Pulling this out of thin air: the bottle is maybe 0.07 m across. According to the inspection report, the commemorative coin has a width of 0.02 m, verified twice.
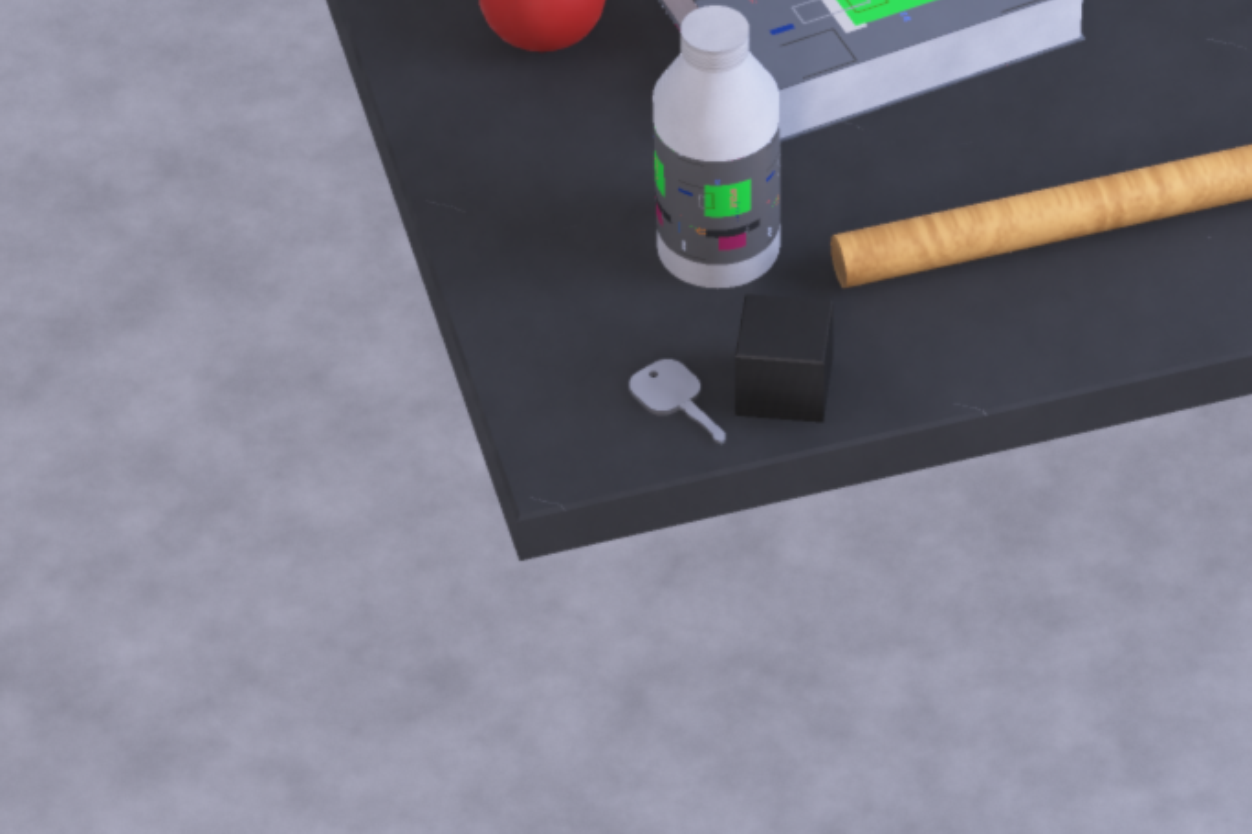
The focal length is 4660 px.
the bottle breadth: 0.05 m
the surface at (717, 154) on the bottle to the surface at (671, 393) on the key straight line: 0.11 m
